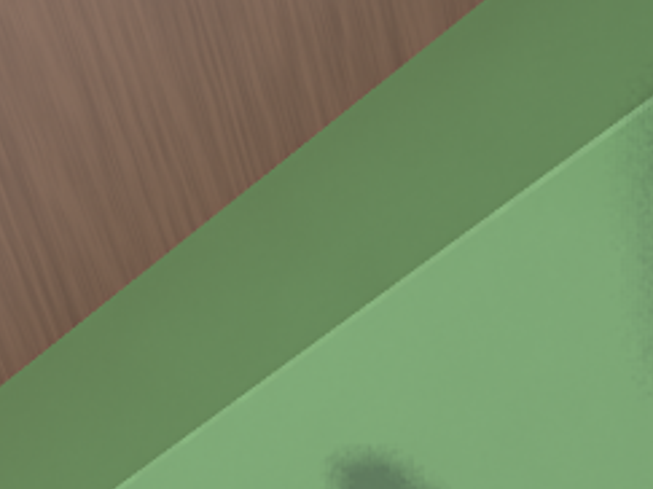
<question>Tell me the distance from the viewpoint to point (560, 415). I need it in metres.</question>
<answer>0.168 m</answer>
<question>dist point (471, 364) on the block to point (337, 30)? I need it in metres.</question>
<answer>0.088 m</answer>
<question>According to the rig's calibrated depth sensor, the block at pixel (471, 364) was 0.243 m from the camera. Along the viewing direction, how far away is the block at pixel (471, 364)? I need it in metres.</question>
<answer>0.243 m</answer>
